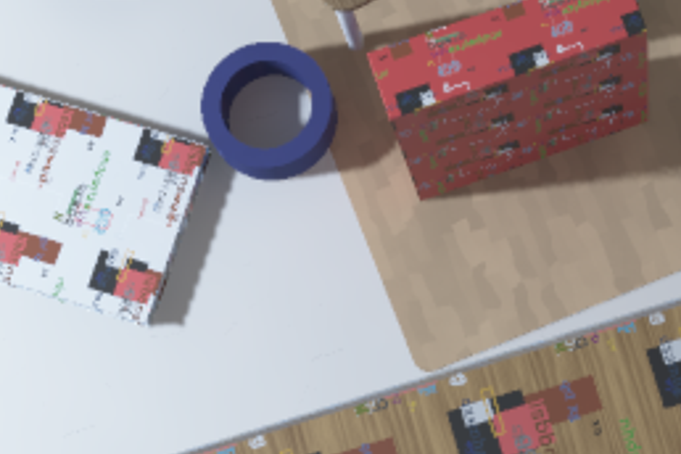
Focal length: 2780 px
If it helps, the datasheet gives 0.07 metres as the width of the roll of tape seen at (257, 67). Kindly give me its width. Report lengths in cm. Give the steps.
Actual span: about 7.0 cm (as stated)
No estimate is needed, so the answer is 7.0 cm.
